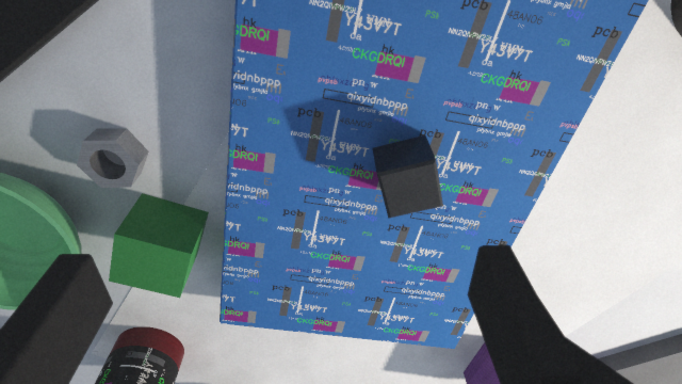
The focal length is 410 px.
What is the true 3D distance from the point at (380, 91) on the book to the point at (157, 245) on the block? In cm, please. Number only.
12.8
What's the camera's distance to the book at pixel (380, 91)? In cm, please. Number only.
17.3
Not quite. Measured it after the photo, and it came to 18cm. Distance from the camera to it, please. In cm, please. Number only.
18
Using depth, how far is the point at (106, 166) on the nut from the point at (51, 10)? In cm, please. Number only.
7.7
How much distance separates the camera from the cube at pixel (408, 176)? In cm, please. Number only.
17.5
